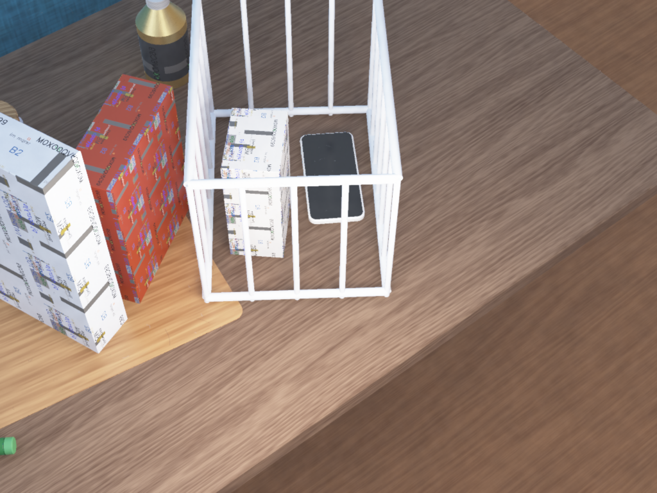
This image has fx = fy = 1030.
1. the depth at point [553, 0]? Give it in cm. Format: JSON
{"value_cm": 253.2}
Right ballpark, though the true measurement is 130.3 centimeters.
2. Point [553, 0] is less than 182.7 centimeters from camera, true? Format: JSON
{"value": true}
